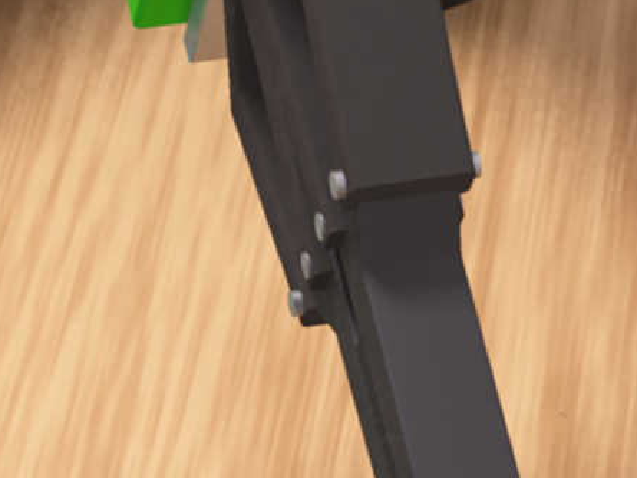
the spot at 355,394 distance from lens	66 cm
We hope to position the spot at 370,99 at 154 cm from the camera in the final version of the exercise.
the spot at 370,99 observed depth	64 cm
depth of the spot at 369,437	66 cm
